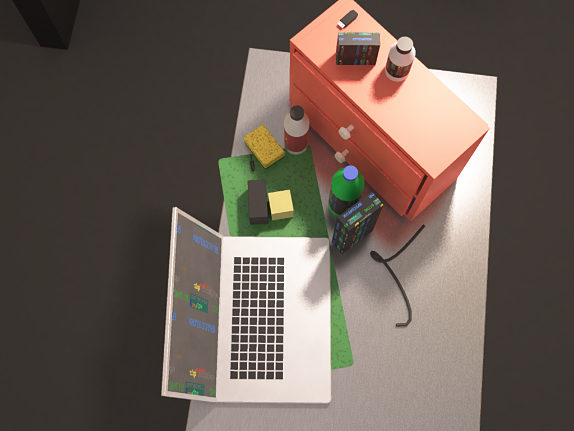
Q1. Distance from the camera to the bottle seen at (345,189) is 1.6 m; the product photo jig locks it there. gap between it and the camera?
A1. The camera is separated from the bottle seen at (345,189) by 1.6 m.

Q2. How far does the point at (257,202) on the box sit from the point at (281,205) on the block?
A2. The direct distance between the point at (281,205) on the block and the point at (257,202) on the box works out to 0.06 m.

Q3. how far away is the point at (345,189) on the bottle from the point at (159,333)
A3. Measured in 3D, the distance from the point at (345,189) on the bottle to the point at (159,333) is 1.23 m.

